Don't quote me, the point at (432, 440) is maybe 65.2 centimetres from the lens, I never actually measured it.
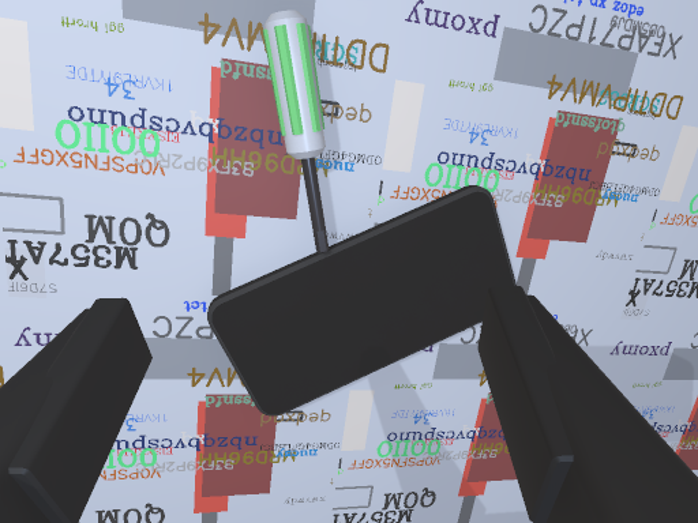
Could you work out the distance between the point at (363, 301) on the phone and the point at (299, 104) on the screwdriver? My estimate is 9.4 centimetres.
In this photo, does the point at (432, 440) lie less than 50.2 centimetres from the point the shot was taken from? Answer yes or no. yes
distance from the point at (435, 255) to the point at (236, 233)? 9.3 centimetres or so.
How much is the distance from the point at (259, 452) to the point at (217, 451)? 2.2 centimetres or so.
